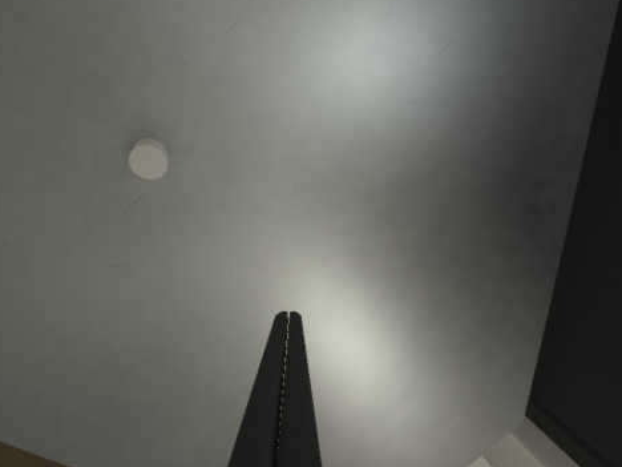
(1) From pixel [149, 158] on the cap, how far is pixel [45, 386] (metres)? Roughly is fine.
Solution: roughly 0.19 meters
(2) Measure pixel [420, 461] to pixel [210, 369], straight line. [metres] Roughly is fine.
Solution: roughly 0.6 meters
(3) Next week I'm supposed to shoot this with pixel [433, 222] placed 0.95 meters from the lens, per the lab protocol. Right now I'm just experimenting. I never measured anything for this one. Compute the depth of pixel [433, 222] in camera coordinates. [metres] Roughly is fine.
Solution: roughly 0.3 meters
